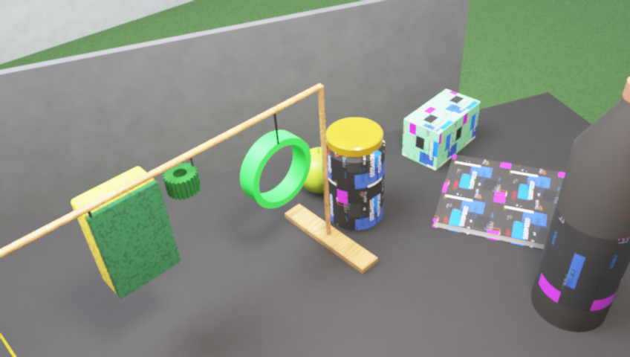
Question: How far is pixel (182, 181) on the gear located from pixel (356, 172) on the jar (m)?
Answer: Taking depth into account, pixel (182, 181) on the gear and pixel (356, 172) on the jar are 0.269 m apart.

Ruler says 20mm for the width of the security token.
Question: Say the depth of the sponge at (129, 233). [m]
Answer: The sponge at (129, 233) sits 0.556 m from the camera.

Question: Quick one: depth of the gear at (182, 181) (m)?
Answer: The camera sees the gear at (182, 181) at a depth of 0.556 m.

